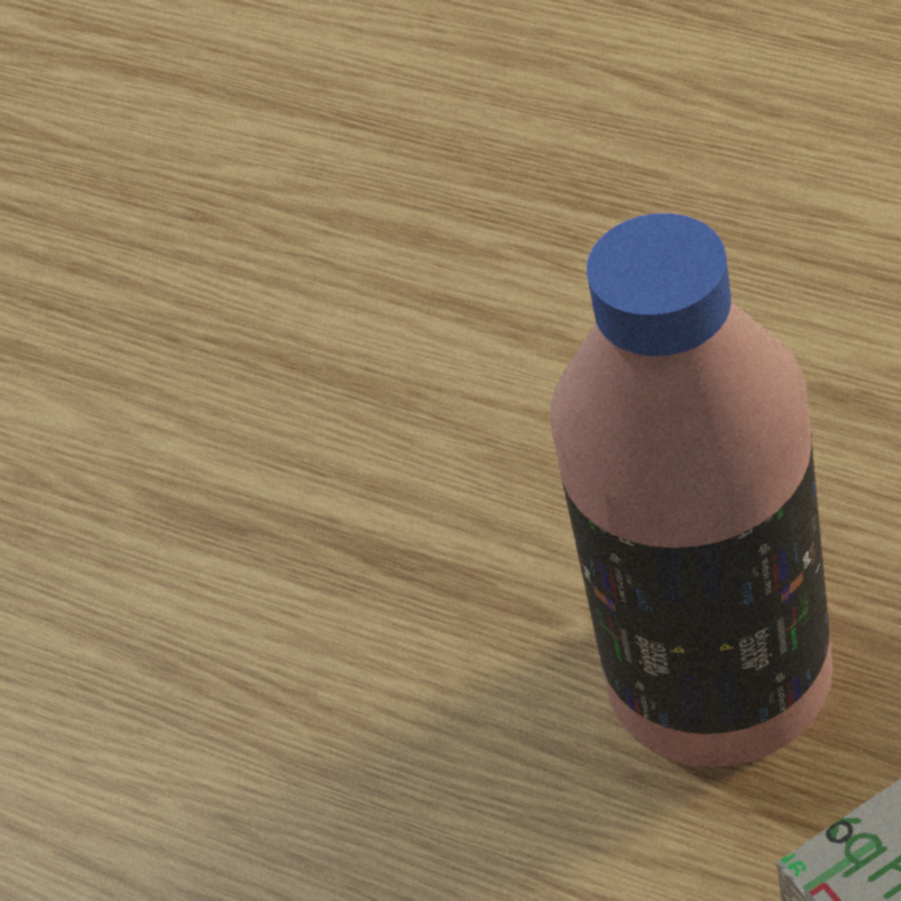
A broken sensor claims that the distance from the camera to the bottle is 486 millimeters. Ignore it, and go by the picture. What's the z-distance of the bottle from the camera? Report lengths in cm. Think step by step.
Real size ≈ 5.6 cm
Opposite edges: (570, 514), (813, 464)
Apparent size = sqrt((813 - 570)^2 + (514 - 464)^2) = 248 px
Focal length ≈ 2500 px
Depth = focal length * real size / apparent size = 2500 * 5.6 / 248 = 56.5 cm
